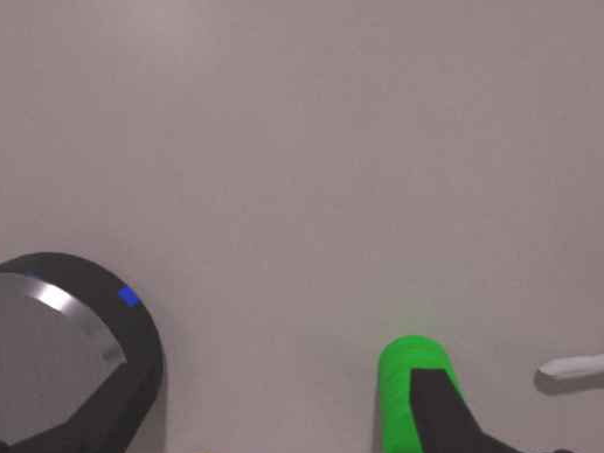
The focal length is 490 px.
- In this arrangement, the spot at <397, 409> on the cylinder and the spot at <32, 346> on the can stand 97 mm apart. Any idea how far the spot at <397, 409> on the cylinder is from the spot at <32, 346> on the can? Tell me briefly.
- It comes to 97 mm.
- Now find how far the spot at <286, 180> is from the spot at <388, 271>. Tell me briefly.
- It comes to 40 mm.
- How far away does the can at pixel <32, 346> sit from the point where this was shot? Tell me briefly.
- The depth is 131 mm.
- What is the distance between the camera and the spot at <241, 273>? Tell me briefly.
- The camera is 149 mm from the spot at <241, 273>.
